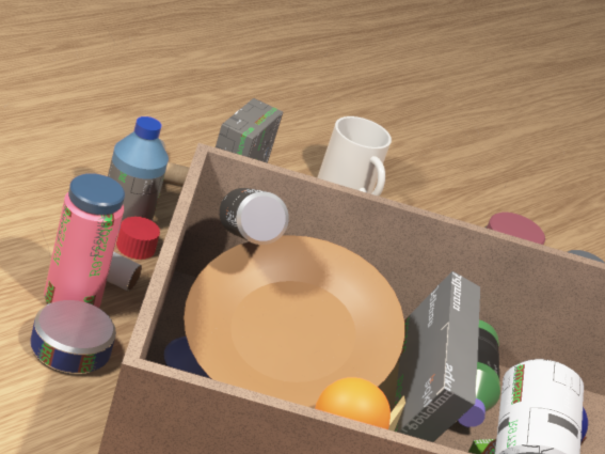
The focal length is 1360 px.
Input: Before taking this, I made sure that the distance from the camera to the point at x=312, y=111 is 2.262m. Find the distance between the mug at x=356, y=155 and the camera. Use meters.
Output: 2.008m.
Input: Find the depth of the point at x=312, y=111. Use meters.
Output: 2.262m.
